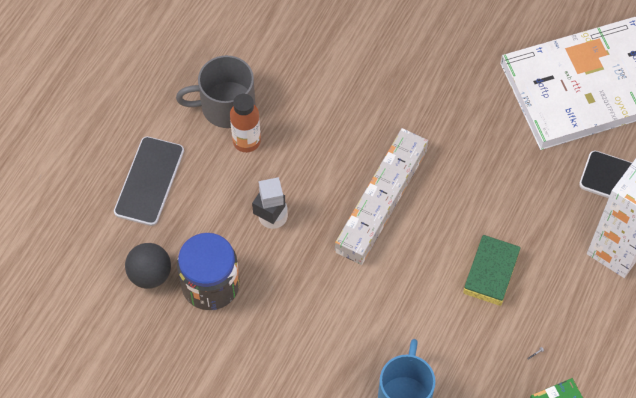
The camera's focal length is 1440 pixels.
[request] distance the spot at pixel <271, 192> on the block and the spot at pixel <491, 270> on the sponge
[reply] about 0.34 m
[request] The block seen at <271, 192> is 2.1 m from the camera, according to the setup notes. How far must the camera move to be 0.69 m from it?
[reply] 1.41 m
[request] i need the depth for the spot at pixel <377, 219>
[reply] about 2.14 m
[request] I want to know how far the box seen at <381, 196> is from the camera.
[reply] about 2.16 m
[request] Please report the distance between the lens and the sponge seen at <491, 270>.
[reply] about 2.11 m
